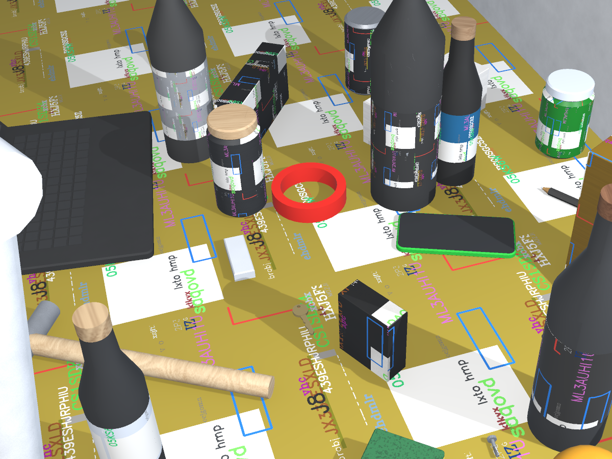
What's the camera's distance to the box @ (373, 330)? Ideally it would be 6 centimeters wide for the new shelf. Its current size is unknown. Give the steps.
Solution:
True size ≈ 8.9 cm
Endpoints: (338, 304), (405, 353)
Apparent size = √((405 − 338)² + (353 − 304)²) = 83 px
Focal length ≈ 880 px
Depth = focal length × true size ÷ apparent size = 880 × 8.9 ÷ 83 = 94.4 cm
